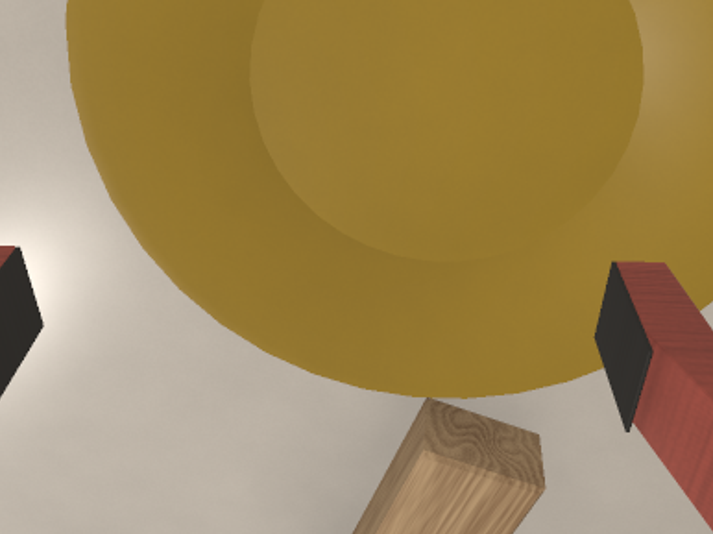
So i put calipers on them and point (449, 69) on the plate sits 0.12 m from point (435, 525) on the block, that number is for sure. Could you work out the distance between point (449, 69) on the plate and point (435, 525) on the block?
0.12 m
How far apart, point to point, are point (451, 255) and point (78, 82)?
0.087 m
